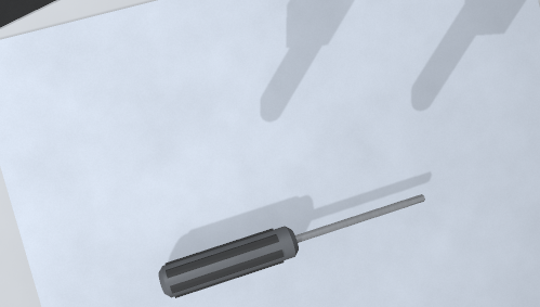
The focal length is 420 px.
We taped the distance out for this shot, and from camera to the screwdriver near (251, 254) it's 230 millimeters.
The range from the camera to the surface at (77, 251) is 232 millimeters.
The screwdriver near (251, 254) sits 230 millimeters from the camera.
